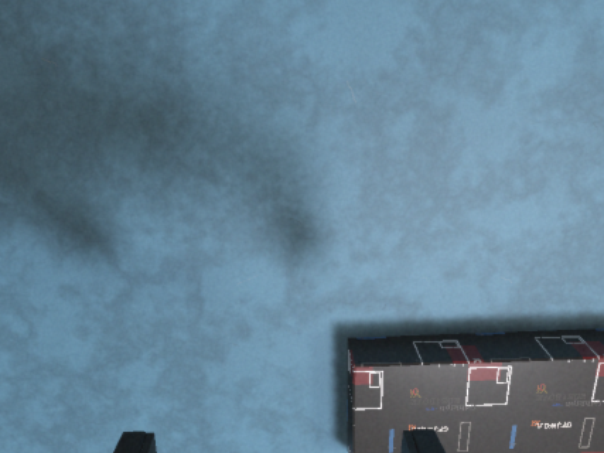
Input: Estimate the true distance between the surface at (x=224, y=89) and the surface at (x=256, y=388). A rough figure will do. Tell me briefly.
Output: Just about 6 inches.
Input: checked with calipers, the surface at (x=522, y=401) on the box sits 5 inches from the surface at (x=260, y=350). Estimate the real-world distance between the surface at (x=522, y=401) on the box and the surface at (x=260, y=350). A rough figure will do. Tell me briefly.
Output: It comes to 5 inches.
